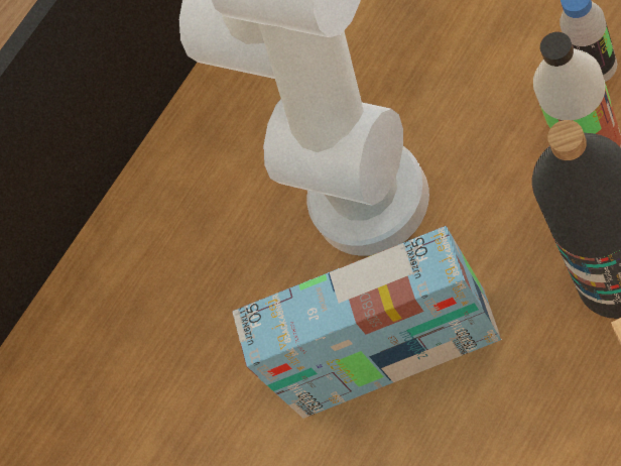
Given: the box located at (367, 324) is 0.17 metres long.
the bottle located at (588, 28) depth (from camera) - 1.15 metres
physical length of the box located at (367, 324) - 0.17 metres
